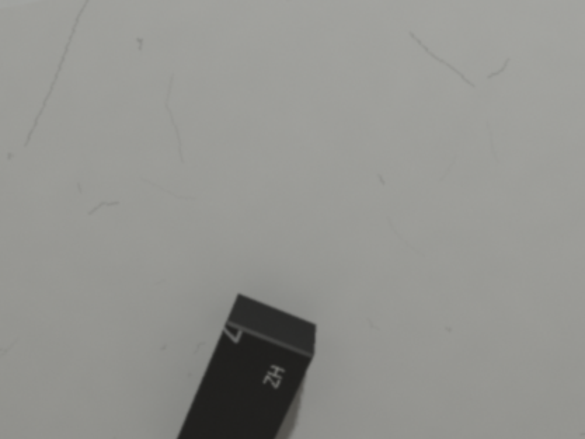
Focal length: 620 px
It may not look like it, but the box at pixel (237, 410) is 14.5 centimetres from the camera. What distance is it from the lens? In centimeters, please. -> 14.5
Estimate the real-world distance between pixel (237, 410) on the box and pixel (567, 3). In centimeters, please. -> 12
